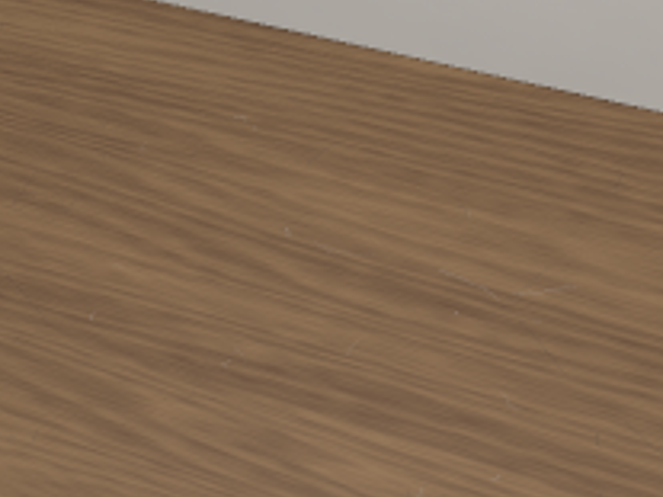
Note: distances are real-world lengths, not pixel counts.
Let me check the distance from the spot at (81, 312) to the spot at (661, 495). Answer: about 9.3 inches
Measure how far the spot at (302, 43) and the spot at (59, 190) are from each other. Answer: about 4.8 inches
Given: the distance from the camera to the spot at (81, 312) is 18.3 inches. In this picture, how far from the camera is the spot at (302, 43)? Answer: about 19.3 inches
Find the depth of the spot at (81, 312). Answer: 18.3 inches
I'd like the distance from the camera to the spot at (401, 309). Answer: about 17.4 inches
